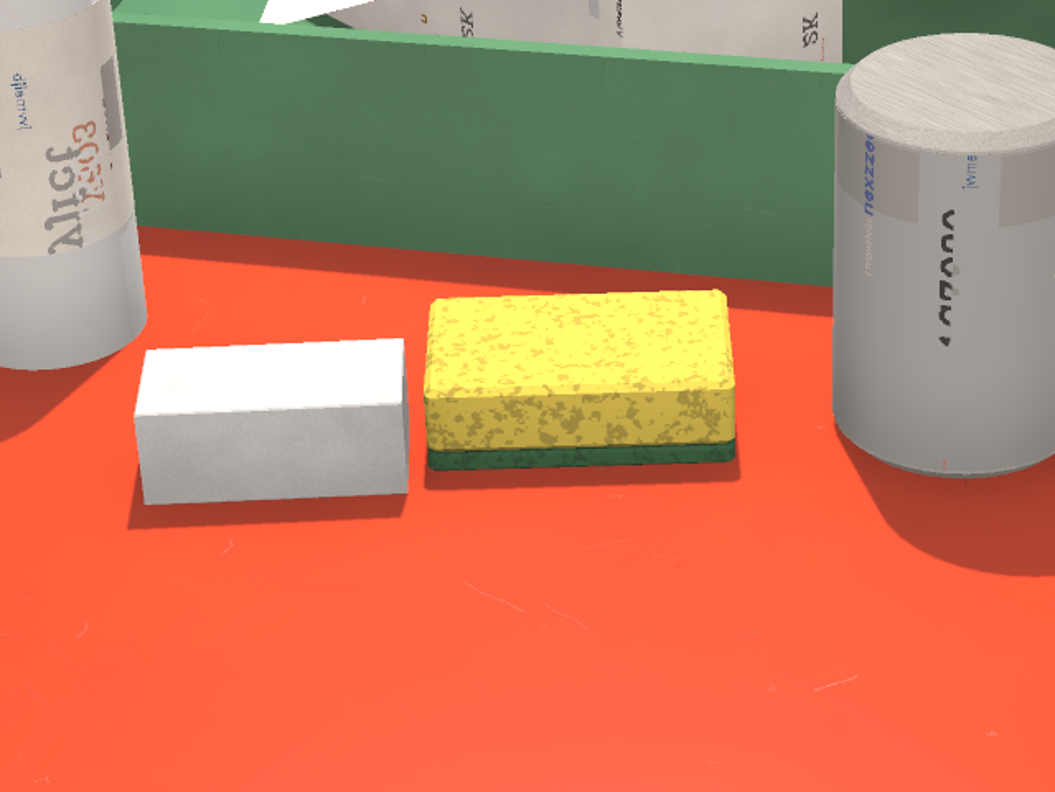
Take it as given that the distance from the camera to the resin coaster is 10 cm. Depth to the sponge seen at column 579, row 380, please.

88.2 cm

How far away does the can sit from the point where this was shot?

83.9 cm

